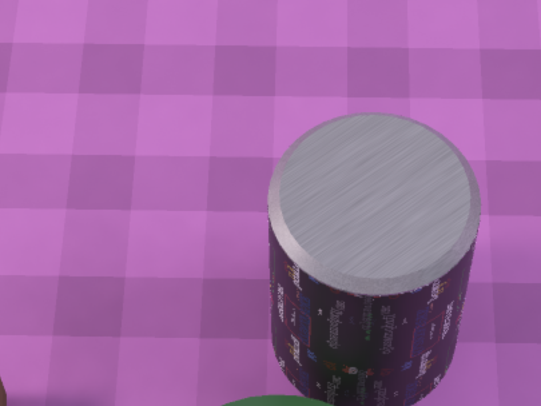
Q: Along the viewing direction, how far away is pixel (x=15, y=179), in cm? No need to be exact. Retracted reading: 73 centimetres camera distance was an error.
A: Approximately 69 centimetres.
